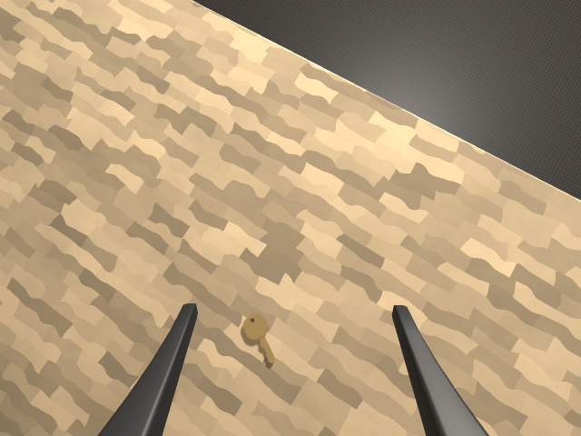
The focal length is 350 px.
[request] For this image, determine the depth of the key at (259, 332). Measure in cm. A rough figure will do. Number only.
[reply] 30
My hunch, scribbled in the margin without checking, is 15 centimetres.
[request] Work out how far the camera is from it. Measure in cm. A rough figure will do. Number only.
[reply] 30
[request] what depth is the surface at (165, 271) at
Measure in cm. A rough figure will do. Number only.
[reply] 32
